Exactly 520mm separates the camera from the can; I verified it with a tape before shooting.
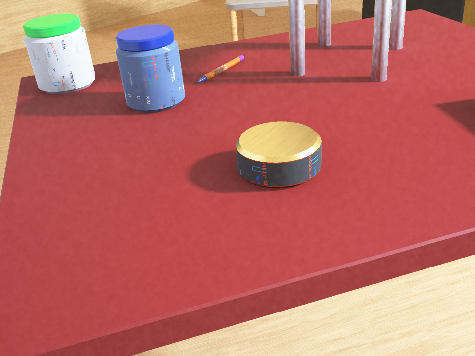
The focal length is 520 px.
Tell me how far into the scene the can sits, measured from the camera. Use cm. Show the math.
Depth ≈ 52.0 cm (given)
Answer: 52.0 cm
